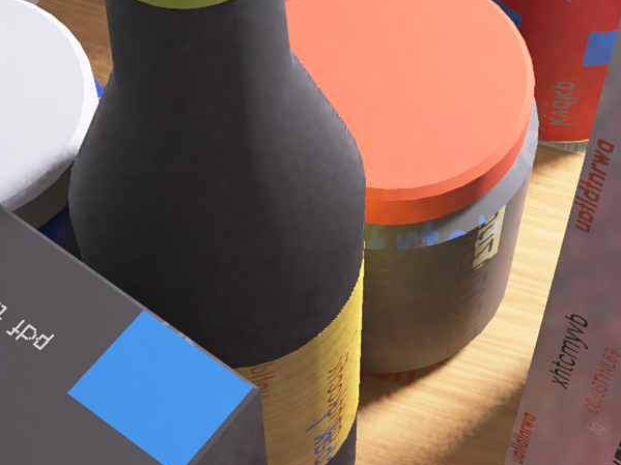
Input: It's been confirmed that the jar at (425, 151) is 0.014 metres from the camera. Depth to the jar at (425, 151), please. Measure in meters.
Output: It looks closer to 0.365 metres, so I'd double-check that 0.014 metres.
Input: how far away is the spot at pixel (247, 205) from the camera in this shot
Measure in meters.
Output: 0.28 metres
